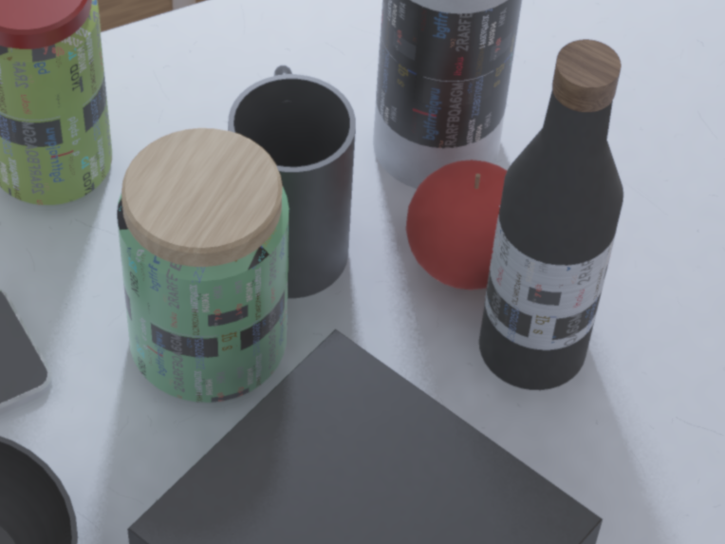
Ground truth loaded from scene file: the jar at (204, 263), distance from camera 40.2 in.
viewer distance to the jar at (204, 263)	40.2 in
